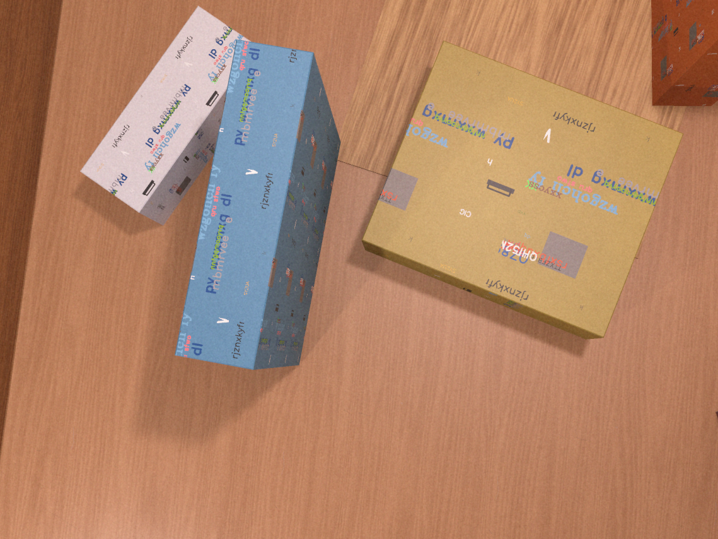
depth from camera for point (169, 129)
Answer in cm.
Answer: around 87.7 centimeters
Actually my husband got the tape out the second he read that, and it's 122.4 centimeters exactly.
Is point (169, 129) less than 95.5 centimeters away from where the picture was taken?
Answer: nope
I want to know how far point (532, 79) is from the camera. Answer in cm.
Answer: around 121.1 centimeters
